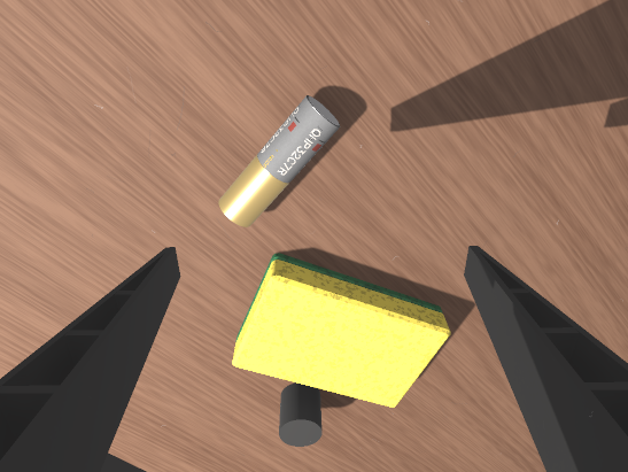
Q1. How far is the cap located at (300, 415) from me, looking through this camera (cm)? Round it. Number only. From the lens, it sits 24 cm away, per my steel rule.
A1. 24

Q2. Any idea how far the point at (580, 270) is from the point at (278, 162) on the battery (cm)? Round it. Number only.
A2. 16

